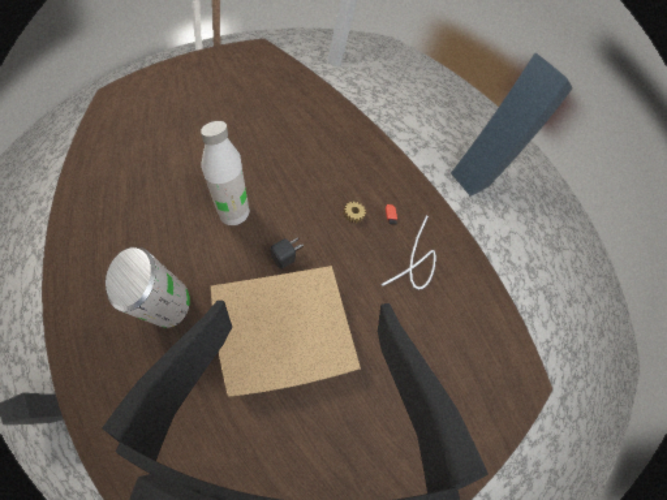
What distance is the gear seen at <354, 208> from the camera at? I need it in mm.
Around 397 mm.
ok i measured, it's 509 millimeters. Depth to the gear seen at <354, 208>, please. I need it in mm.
509 mm.
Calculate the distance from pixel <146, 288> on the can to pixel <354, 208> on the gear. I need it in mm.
Around 420 mm.
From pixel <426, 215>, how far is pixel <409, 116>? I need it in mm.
Around 2376 mm.
